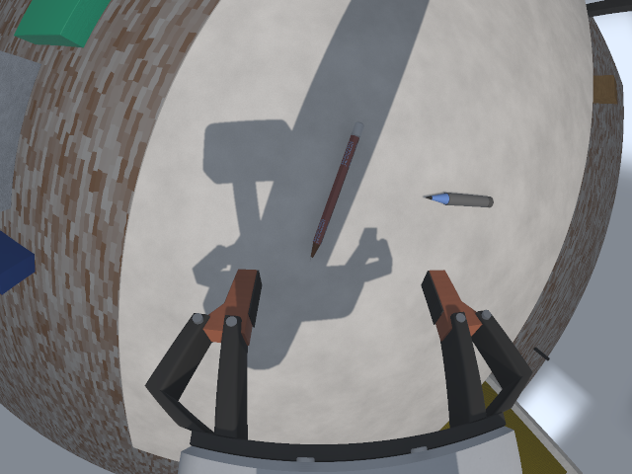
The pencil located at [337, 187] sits 18.7 cm from the camera.
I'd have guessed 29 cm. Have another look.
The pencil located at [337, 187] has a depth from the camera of 18.7 cm.
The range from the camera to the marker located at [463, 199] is 20.7 cm.
